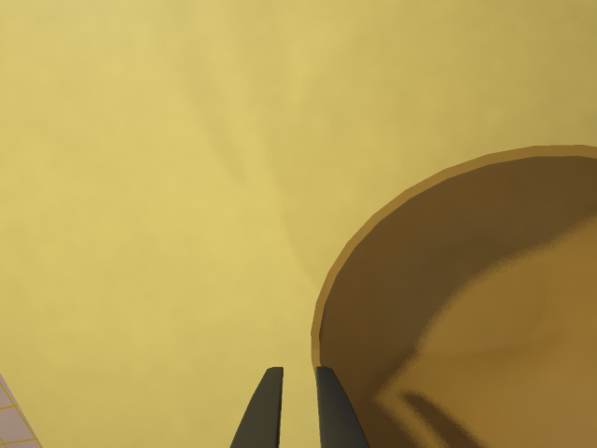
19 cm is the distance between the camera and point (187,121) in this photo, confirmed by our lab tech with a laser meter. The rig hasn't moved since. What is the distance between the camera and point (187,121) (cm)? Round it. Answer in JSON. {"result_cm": 19}
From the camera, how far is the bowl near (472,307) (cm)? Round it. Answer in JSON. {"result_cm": 19}
